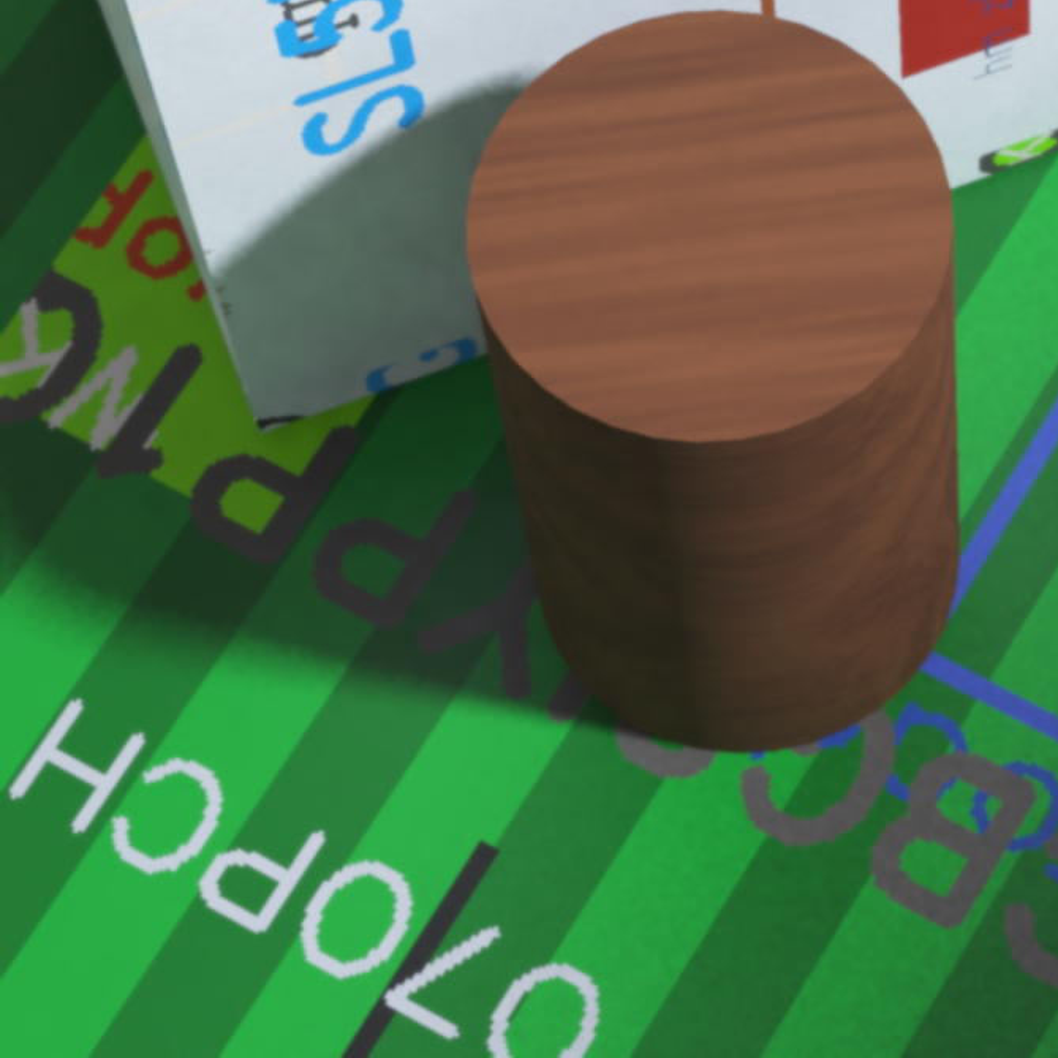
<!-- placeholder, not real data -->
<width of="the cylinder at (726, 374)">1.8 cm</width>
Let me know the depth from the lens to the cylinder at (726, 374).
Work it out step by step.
True span ~ 3.8 cm
Edge pixels: (503, 428), (953, 334)
Span in pixels = sqrt((953 - 503)**2 + (428 - 334)**2) = 460 px
Focal length ~ 5120 px
Depth = focal length * true span / span in pixels = 5120 * 3.8 / 460 = 42.3 cm
